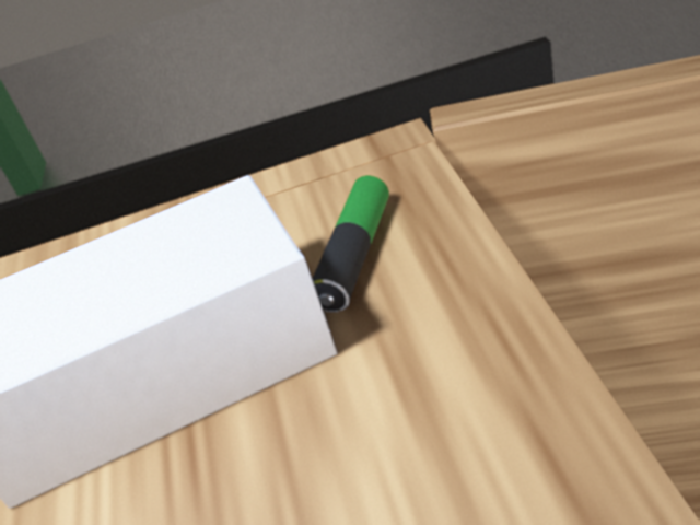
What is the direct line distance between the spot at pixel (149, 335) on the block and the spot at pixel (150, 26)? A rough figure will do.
4.66 meters
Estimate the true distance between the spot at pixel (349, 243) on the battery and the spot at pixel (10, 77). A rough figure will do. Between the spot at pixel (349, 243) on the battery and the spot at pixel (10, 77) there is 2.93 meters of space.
2.93 meters
